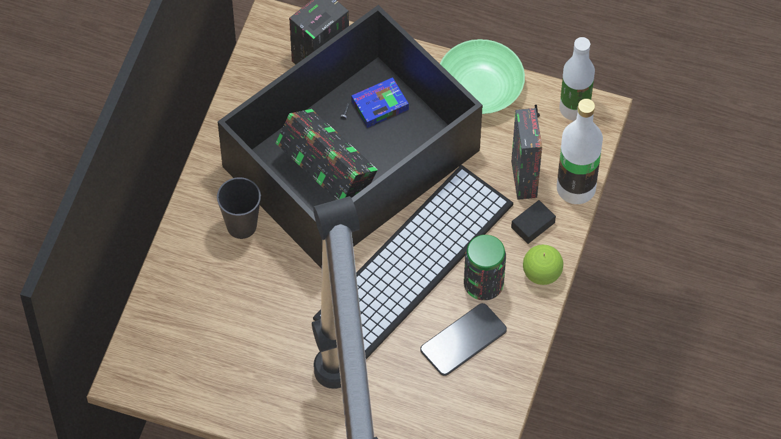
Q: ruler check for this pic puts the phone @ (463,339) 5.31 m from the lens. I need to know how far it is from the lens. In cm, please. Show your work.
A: Depth: about 531.0 cm (as stated)
No estimate is needed, so the answer is 531.0 cm.
